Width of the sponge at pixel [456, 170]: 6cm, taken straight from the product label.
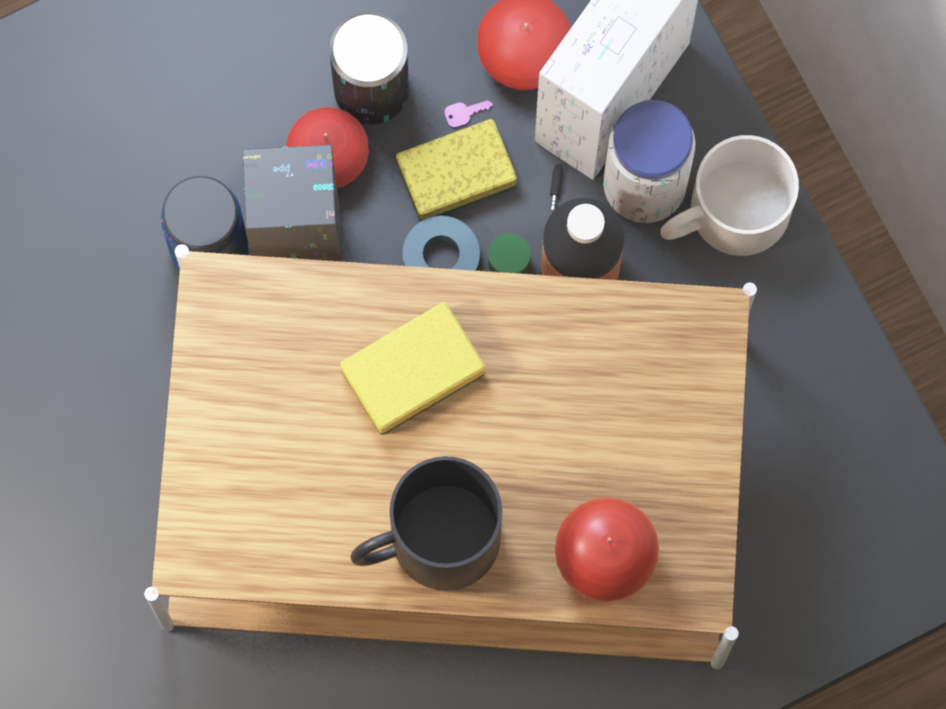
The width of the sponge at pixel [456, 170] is 6cm.
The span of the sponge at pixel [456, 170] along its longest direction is 9cm.
